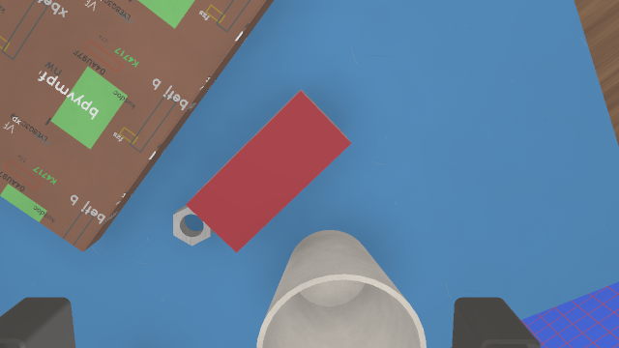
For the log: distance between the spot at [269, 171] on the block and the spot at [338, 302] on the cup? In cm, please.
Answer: Approximately 12.5 centimetres
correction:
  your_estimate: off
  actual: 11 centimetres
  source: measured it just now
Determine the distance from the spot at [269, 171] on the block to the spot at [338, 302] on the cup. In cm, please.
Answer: 11 centimetres
